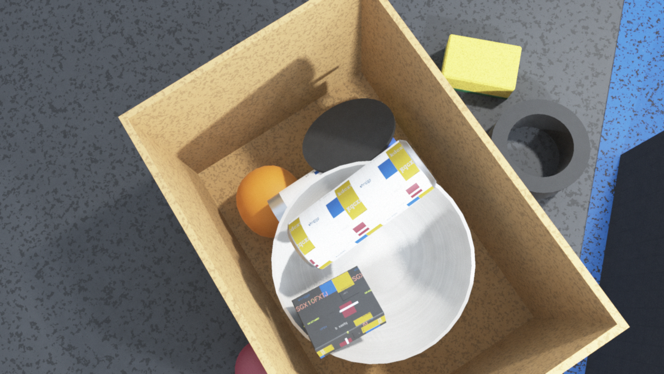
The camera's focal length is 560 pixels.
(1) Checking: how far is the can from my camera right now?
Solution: 47.6 cm
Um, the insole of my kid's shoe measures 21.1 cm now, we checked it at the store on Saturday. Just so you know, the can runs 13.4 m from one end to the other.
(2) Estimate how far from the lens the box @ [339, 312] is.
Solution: 50.1 cm
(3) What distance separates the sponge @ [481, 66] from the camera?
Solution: 68 cm
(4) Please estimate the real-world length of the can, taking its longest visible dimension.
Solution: Roughly 13.4 cm. The 13.4 m figure must have the wrong number or unit.
